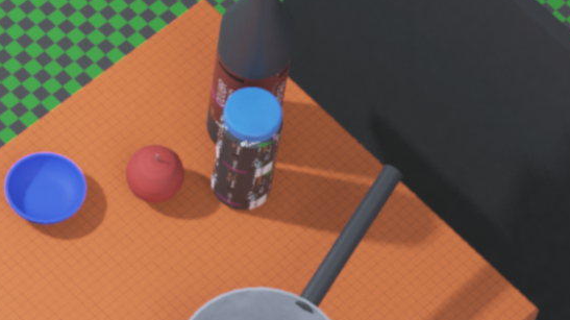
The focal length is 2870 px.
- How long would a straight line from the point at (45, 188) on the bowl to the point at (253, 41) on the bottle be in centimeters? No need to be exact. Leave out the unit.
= 29
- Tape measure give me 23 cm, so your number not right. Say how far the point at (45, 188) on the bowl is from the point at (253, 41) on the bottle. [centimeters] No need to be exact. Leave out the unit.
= 23
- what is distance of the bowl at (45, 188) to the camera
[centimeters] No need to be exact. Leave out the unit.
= 235
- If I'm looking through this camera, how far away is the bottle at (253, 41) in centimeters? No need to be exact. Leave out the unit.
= 225
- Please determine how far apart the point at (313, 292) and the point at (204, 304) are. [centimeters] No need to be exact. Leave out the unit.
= 9
